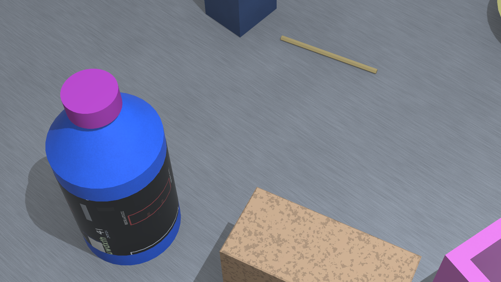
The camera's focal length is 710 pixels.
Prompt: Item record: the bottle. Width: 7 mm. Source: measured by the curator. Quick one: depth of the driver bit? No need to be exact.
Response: approximately 56 centimeters

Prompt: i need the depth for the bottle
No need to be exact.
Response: approximately 38 centimeters

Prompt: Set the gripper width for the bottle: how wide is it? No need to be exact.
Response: Roughly 7 centimeters. The 7 mm figure must have the wrong number or unit.

